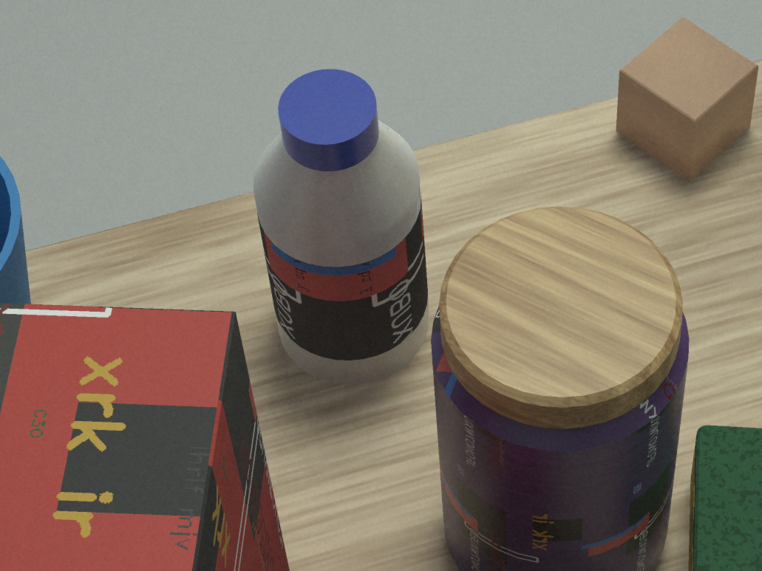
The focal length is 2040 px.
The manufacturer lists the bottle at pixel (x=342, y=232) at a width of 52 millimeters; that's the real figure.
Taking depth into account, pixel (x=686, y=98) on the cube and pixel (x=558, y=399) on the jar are 215 millimeters apart.
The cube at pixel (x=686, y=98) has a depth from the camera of 733 millimeters.
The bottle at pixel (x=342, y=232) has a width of 52 millimeters.
